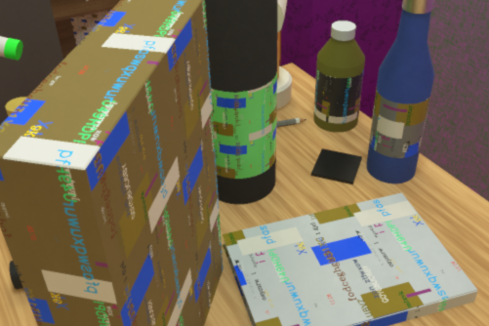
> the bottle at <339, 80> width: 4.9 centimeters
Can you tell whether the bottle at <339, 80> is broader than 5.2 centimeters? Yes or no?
no
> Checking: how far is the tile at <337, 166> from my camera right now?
61.4 centimeters
